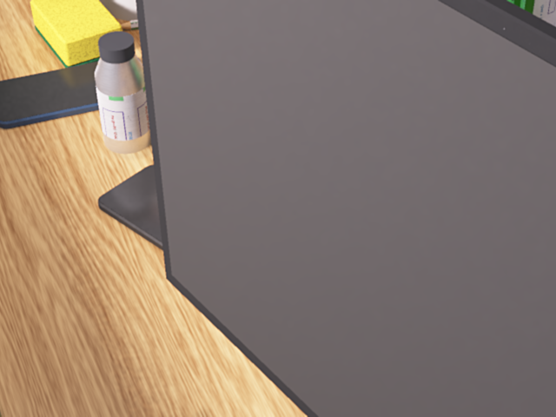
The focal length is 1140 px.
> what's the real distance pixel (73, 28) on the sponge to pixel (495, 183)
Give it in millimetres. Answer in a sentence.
It's about 736 mm.
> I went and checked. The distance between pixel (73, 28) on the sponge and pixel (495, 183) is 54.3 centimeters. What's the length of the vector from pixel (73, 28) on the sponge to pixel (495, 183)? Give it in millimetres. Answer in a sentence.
The answer is 543 mm.
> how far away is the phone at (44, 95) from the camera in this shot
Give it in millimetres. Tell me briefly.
782 mm from the camera.
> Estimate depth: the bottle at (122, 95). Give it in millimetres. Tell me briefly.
Depth: 712 mm.
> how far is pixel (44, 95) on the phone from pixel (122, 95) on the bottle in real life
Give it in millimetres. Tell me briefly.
Straight line: 94 mm.
